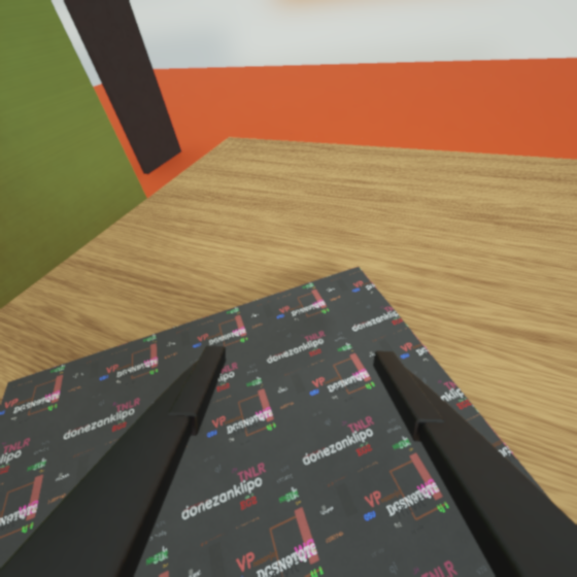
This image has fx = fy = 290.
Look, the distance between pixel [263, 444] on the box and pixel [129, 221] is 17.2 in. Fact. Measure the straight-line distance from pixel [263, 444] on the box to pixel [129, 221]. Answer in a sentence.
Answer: From pixel [263, 444] on the box to pixel [129, 221] it is 17.2 in.
